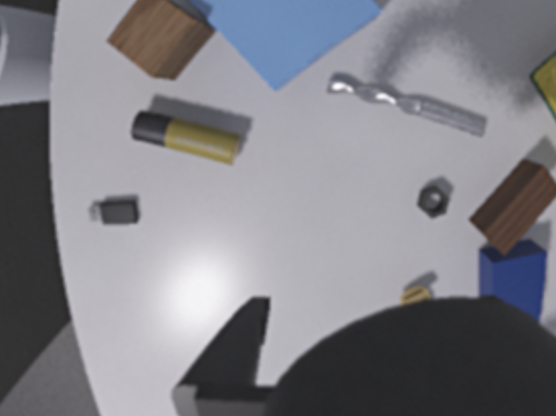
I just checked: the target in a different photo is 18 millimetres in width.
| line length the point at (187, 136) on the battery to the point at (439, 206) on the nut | 171 millimetres |
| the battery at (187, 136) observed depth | 218 millimetres |
